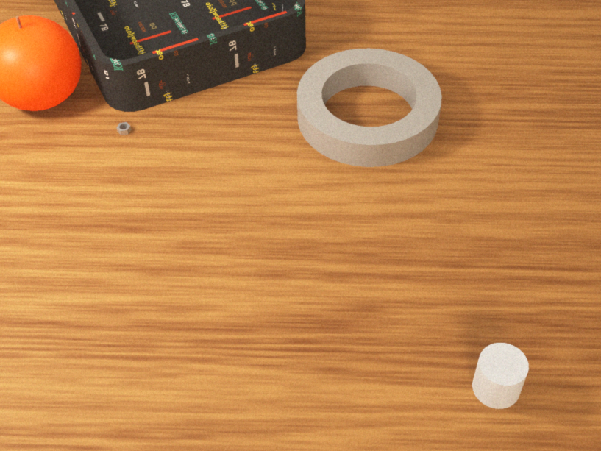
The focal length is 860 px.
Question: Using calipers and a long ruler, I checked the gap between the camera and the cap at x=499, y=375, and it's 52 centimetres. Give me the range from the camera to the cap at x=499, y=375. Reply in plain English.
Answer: The camera is 52 centimetres from the cap at x=499, y=375.

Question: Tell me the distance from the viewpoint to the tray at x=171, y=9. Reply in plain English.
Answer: It's 80.5 centimetres away.

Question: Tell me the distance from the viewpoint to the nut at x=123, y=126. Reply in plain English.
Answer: The camera is 70.5 centimetres from the nut at x=123, y=126.

